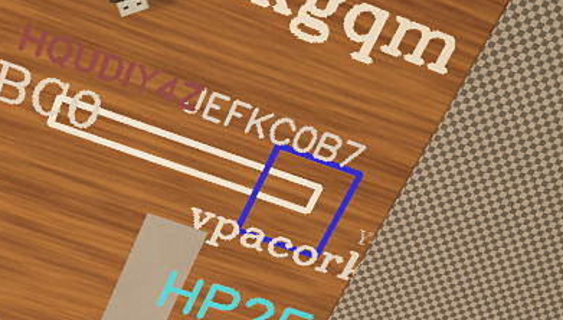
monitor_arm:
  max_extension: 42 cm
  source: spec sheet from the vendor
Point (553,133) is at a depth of 119 cm.
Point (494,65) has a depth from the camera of 113 cm.
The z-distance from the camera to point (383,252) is 125 cm.
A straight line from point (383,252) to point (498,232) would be 15 cm long.
